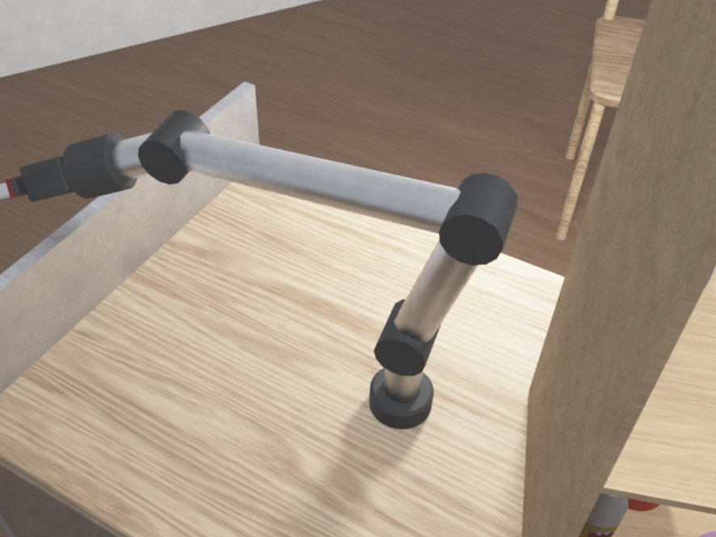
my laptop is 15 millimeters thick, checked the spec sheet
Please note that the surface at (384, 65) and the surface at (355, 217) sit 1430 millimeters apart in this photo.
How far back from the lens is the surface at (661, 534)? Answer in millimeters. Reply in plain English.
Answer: That's 710 millimetres.
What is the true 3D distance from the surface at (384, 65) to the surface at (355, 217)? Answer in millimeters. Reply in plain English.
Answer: Based on your figure, 1430 millimetres.
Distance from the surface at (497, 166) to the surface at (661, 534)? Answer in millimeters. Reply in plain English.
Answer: Straight line: 1387 millimetres.
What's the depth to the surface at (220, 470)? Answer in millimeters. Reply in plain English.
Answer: 749 millimetres.
